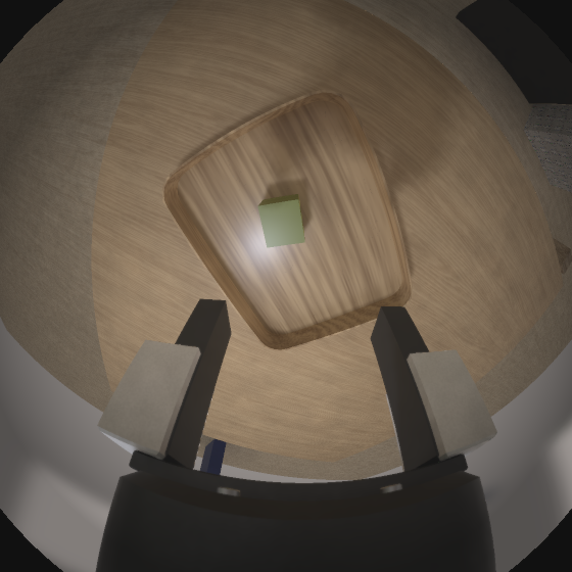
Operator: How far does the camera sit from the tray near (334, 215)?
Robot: 8.1 inches
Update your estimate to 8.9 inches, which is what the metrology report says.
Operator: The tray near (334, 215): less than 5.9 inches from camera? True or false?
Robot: false
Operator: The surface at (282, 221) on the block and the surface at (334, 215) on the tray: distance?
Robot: 2.5 inches
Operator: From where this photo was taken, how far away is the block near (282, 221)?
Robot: 7.8 inches
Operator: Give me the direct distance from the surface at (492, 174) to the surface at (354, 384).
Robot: 16.3 inches
